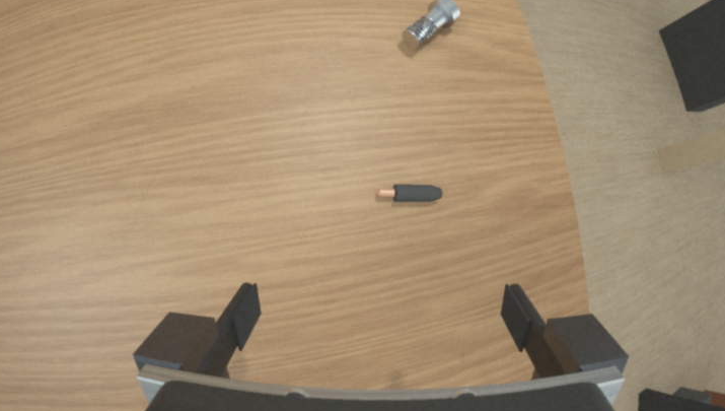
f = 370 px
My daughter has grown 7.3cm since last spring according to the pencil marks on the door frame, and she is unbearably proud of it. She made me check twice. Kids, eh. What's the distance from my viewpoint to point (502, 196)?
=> Around 26.4cm
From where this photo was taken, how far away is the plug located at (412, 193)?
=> Around 23.7cm
